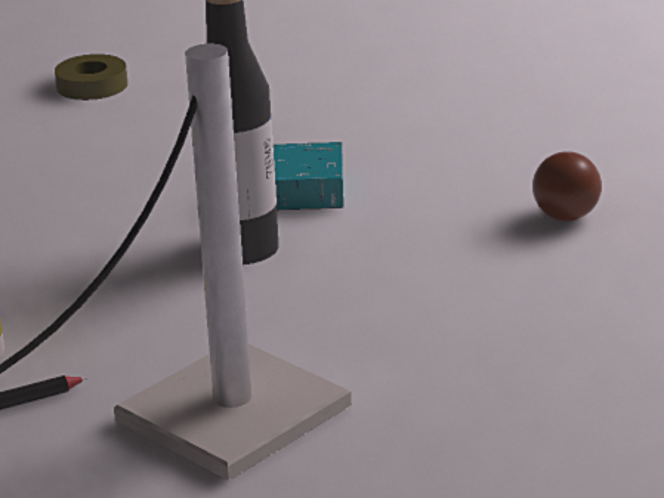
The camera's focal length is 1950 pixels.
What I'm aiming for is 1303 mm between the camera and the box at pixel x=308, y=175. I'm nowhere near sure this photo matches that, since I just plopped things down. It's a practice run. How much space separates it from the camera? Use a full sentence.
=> In camera coordinates, the box at pixel x=308, y=175 has a depth of 1621 mm.
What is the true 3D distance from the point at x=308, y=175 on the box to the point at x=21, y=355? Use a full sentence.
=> The point at x=308, y=175 on the box and the point at x=21, y=355 are 485 mm apart.
